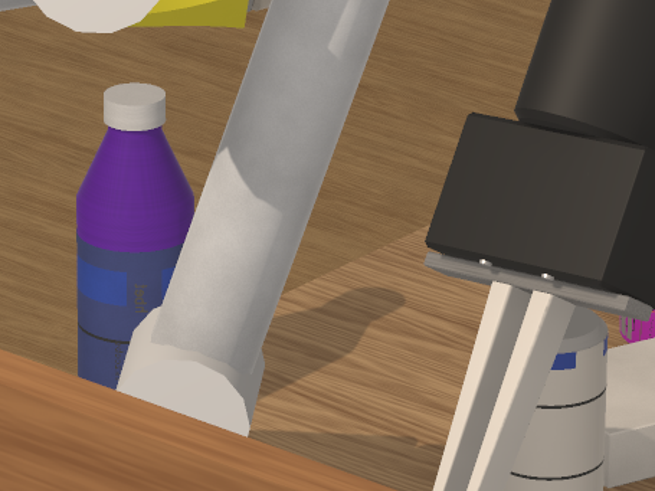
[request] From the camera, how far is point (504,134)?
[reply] 216 cm
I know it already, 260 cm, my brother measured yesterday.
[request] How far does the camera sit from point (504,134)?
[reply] 260 cm
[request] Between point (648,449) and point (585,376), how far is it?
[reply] 21 cm
